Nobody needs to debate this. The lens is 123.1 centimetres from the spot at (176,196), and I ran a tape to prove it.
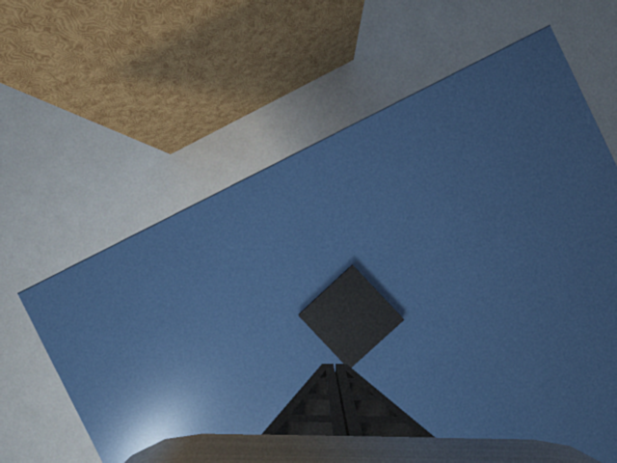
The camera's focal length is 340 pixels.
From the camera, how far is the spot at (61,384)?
127.7 centimetres.

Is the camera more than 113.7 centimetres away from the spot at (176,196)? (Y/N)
Y

